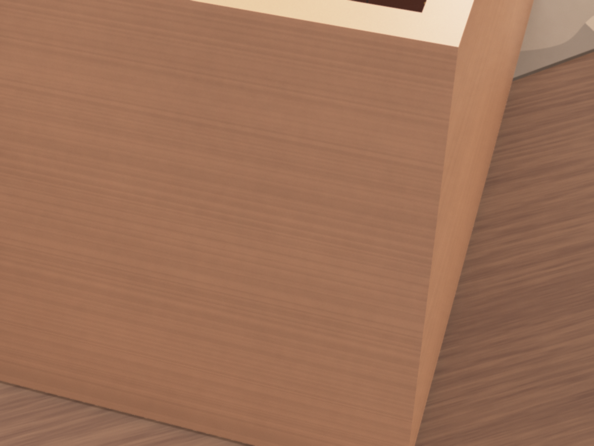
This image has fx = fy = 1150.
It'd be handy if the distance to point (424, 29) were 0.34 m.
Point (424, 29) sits 0.32 m from the camera.
